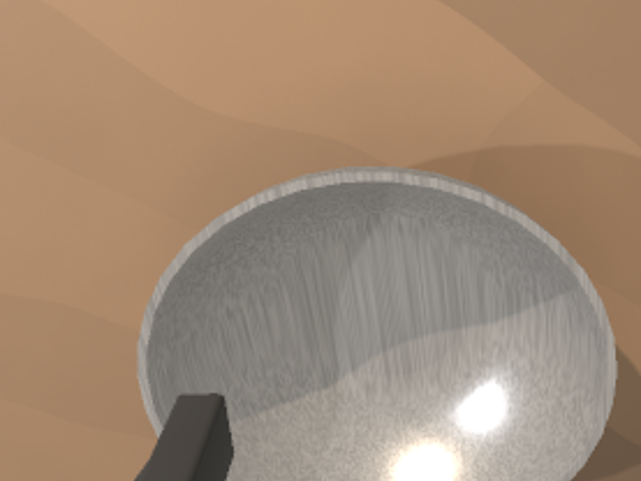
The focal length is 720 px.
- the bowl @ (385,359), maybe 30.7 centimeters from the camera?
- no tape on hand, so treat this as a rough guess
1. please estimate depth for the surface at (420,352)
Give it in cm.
28.4 centimeters
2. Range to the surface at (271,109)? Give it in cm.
25 centimeters
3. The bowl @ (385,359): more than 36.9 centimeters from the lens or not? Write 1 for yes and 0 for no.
0
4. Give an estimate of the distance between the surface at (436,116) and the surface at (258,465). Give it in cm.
14.7 centimeters
